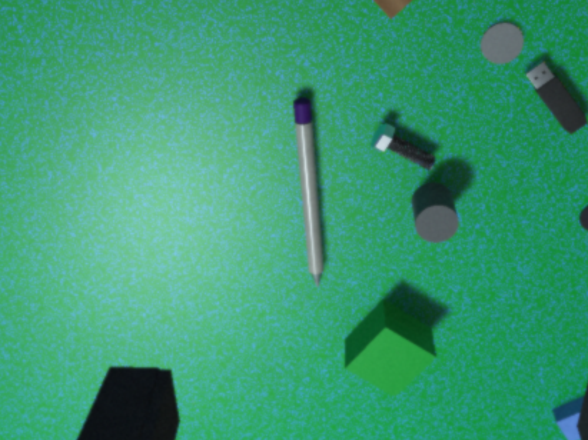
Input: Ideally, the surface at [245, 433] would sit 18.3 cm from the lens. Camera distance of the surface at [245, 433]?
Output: 60.5 cm.
